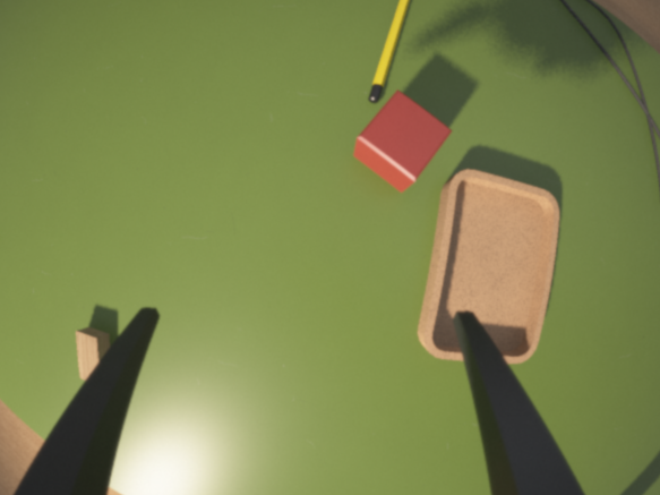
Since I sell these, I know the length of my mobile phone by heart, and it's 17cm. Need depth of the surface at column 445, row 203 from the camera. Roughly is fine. It's roughly 20cm from the lens.
